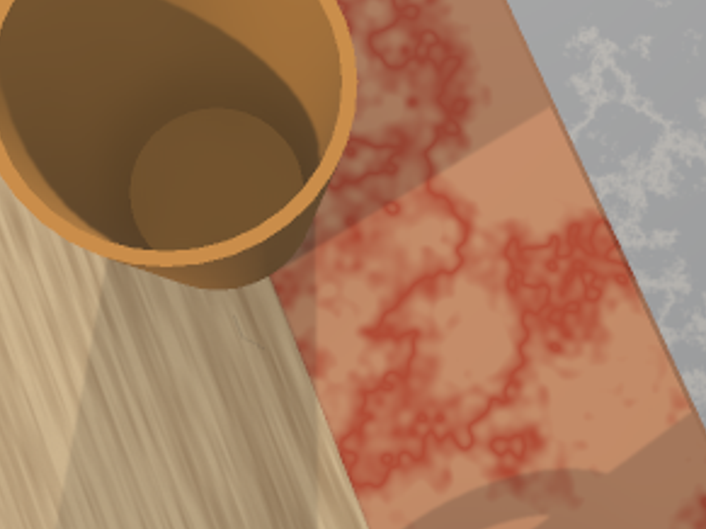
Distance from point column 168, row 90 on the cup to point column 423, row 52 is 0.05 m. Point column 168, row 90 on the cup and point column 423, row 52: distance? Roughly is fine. 0.05 m
